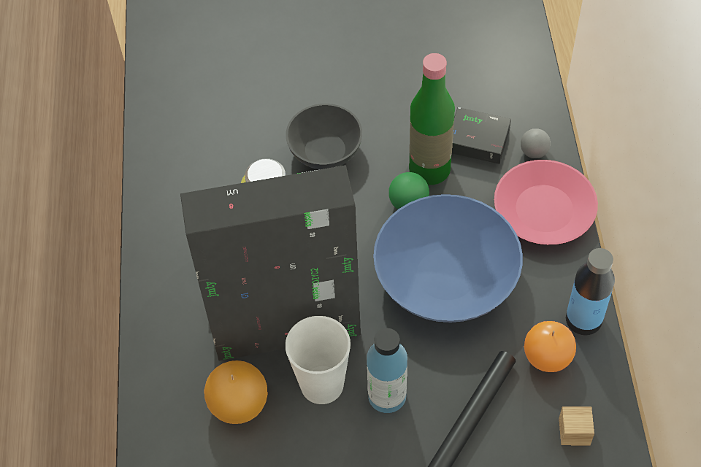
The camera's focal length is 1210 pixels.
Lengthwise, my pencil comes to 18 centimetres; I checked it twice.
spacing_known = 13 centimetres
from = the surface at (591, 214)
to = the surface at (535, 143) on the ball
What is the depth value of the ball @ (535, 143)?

170 centimetres.

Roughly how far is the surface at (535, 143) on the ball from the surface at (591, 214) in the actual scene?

13 centimetres.

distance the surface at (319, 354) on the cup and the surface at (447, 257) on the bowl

23 centimetres.

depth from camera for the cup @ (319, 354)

153 centimetres.

